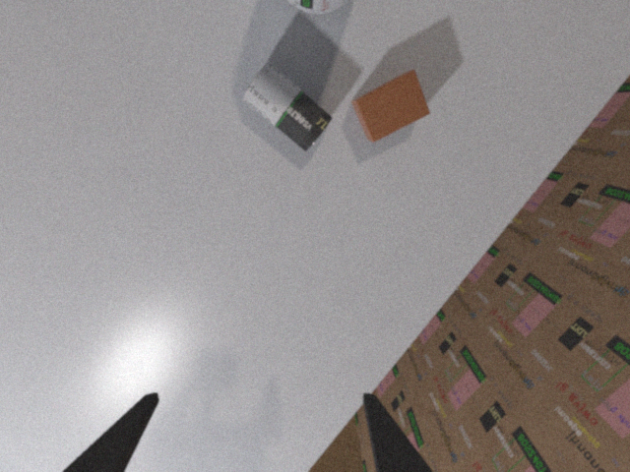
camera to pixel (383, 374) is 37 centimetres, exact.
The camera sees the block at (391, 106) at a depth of 24.8 centimetres.
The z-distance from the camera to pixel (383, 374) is 37 centimetres.
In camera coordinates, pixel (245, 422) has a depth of 39 centimetres.
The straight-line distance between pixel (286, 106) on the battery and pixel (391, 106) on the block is 7.5 centimetres.
